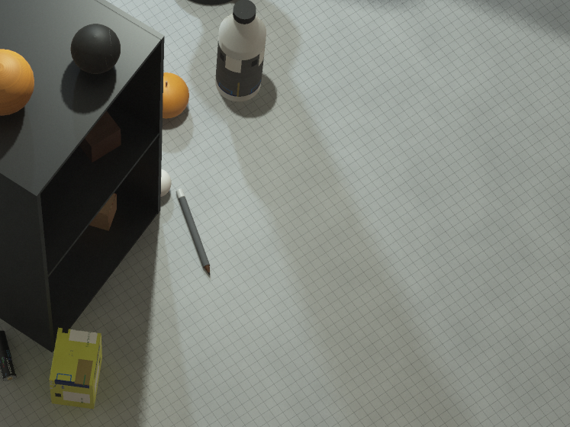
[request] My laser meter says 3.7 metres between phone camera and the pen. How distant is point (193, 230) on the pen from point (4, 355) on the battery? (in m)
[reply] 0.4 metres
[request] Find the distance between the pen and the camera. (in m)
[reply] 3.7 metres
